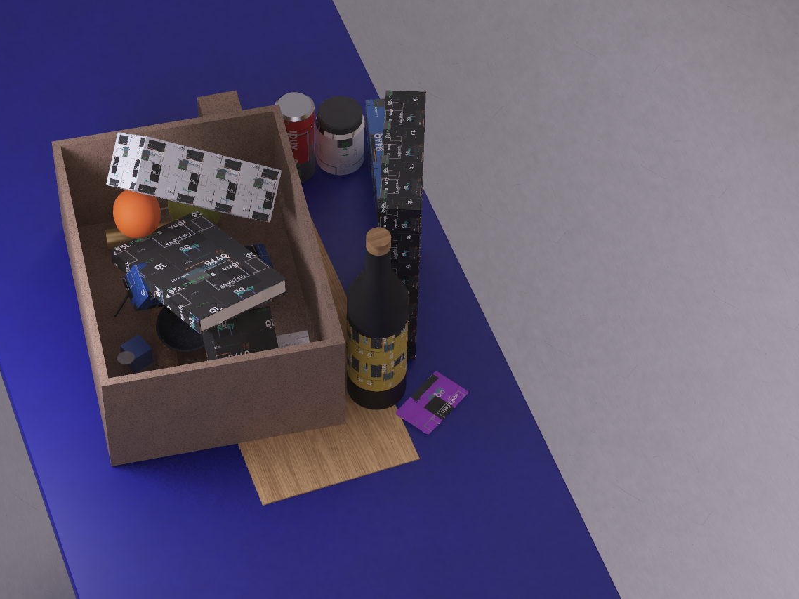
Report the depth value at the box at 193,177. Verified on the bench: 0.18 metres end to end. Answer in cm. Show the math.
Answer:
Real size: about 18.0 cm (your figure)
Endpoints: (112, 157), (275, 196)
Apparent size = sqrt((275 - 112)^2 + (196 - 157)^2) = 168 px
Focal length: about 2650 px
Depth = focal length * real size / apparent size = 2650 * 18.0 / 168 = 283.9 cm
